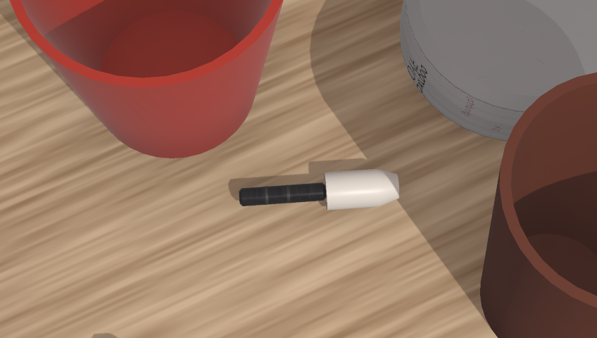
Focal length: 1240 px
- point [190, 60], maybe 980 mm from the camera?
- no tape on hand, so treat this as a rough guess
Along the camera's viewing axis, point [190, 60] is 450 mm out.
